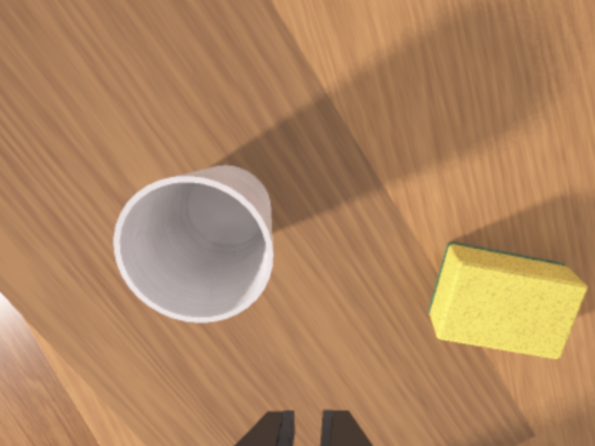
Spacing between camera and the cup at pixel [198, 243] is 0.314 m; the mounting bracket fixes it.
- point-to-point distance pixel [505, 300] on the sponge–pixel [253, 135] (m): 0.172
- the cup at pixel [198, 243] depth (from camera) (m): 0.314
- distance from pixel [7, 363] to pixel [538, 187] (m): 0.982
